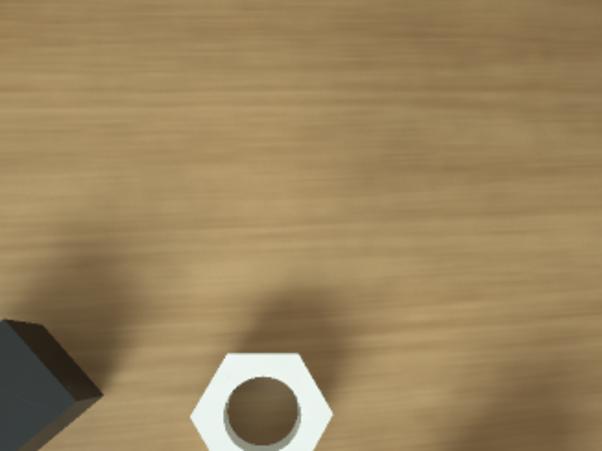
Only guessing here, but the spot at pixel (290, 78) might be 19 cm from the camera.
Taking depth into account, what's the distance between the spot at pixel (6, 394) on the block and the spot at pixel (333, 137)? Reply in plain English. They're about 14 cm apart.
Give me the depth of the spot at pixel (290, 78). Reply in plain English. I'd estimate 24 cm.
